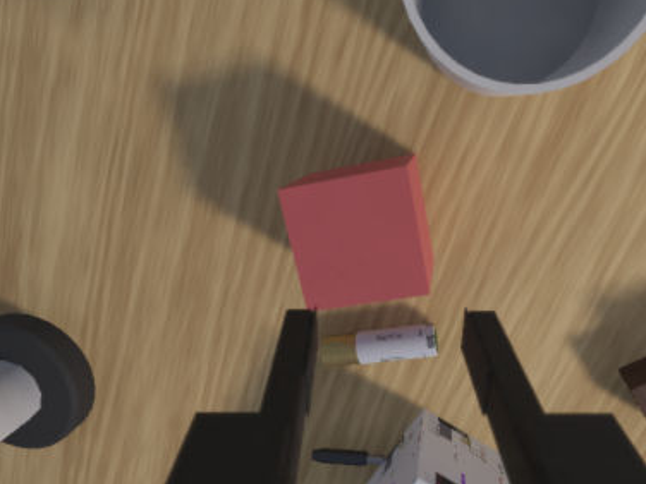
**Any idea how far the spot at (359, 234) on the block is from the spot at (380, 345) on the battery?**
around 83 mm

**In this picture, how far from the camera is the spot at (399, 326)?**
around 309 mm

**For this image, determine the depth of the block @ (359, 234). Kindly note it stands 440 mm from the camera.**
440 mm

